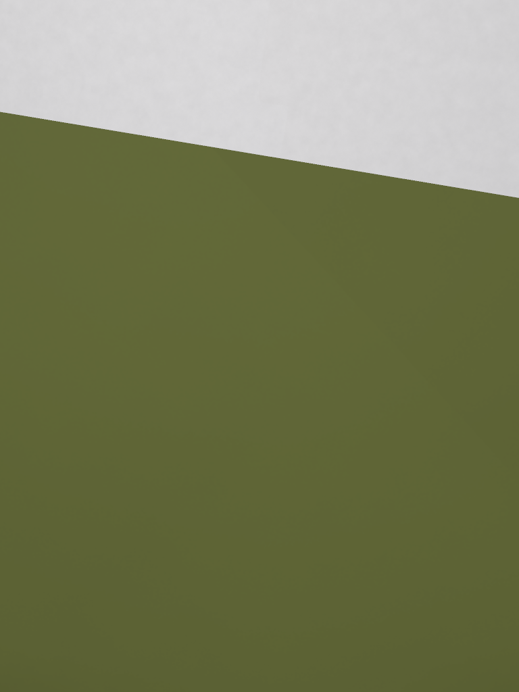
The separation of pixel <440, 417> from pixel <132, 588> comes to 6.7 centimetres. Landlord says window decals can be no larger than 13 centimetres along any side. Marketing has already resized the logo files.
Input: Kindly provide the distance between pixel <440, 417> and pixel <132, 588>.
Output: 6.7 centimetres
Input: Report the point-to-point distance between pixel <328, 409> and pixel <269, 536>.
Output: 2.7 centimetres
